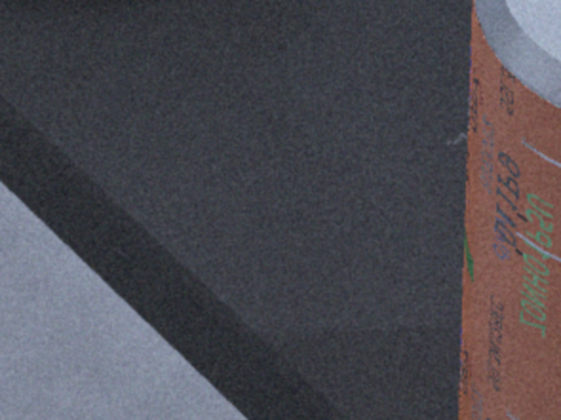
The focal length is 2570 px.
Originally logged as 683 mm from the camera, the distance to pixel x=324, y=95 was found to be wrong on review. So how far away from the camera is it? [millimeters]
569
